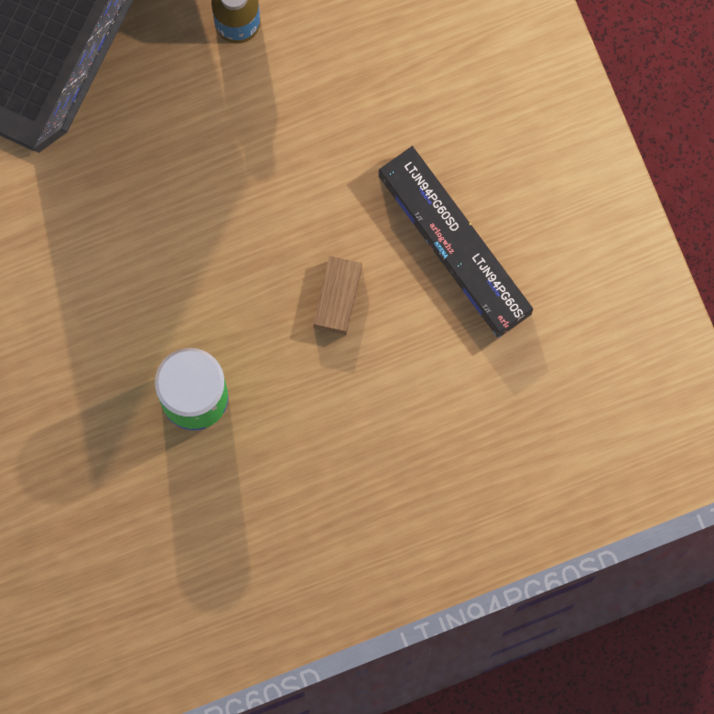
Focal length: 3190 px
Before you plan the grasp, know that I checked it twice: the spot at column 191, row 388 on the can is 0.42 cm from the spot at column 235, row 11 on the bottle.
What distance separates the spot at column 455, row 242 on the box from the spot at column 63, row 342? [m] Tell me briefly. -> ~0.44 m
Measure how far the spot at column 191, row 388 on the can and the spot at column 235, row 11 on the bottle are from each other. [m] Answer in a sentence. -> It looks closer to 0.42 m, so I'd double-check that 0.42 cm.
